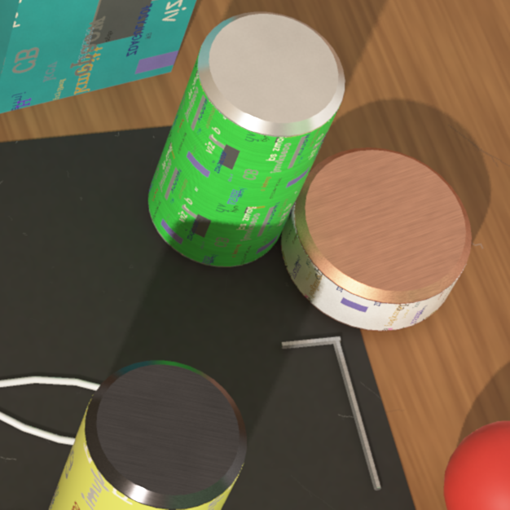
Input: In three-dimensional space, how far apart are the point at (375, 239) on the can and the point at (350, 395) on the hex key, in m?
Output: 0.074 meters
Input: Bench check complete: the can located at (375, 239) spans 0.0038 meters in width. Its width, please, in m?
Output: That 0.0038 meters doesn't fit this picture. I'd estimate 0.083 meters.
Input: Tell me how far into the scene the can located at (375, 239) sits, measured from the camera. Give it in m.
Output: 1.166 meters
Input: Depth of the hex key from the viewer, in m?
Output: 1.158 meters
